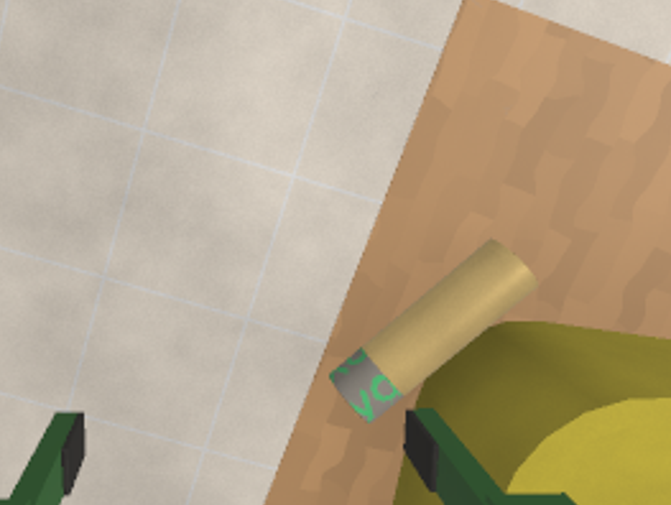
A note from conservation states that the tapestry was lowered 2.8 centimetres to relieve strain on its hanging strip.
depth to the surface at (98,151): 19.5 centimetres.
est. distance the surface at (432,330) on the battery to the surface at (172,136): 10.4 centimetres.
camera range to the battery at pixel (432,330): 20.7 centimetres.
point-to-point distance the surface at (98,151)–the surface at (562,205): 15.6 centimetres.
